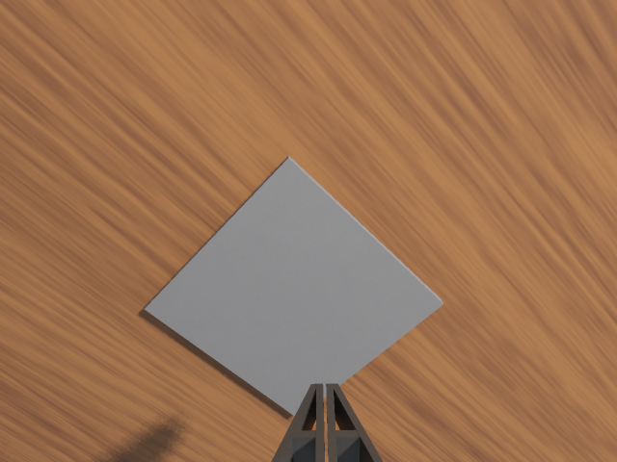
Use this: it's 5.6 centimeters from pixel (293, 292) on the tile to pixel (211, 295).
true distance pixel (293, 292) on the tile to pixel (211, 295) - 5.6 centimeters
